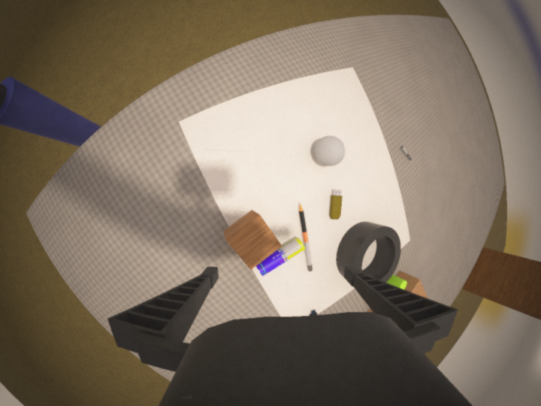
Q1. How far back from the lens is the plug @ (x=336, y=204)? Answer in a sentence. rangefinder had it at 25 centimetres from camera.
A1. It's 25 centimetres.

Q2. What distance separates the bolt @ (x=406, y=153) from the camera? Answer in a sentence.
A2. The depth is 28.6 centimetres.

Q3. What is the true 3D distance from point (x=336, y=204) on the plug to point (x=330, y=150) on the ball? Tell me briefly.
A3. Straight line: 7 centimetres.

